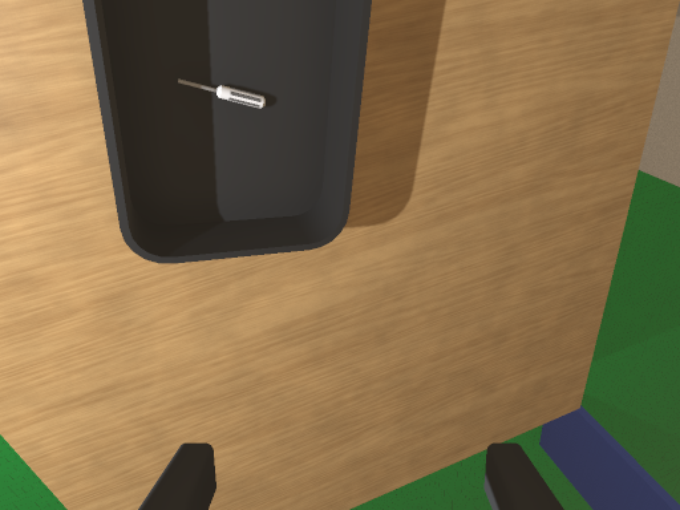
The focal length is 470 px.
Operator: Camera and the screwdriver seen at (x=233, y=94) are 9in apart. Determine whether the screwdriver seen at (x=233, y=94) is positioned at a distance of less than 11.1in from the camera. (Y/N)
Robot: Y
